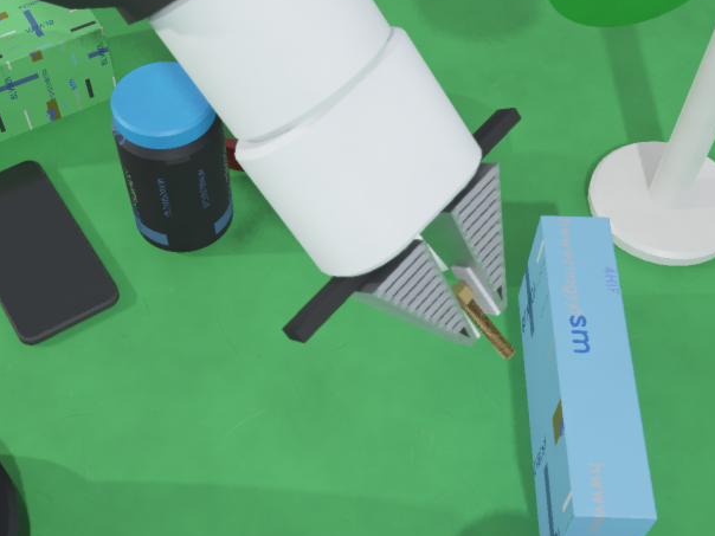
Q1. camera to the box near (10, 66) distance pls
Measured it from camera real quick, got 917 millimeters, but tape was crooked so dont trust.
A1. I'd estimate 699 millimeters.

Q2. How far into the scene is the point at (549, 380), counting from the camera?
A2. Looks like 564 millimeters.

